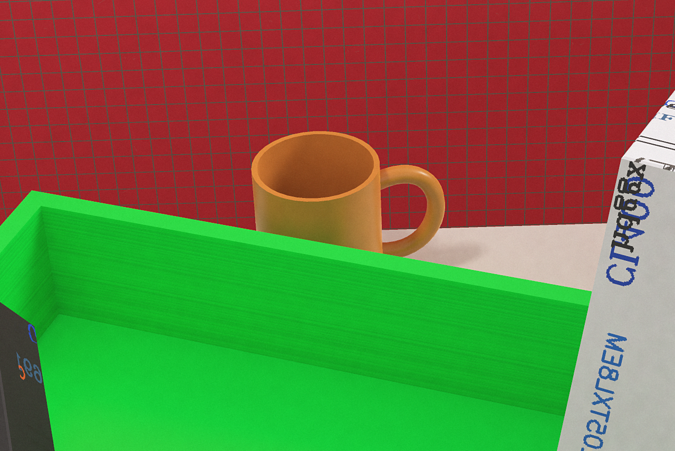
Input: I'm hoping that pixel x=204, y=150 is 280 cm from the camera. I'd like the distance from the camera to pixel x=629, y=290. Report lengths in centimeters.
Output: approx. 60.2 cm
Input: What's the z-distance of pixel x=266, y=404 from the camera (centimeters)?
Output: approx. 91.2 cm
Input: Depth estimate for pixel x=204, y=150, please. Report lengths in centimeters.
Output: approx. 128 cm
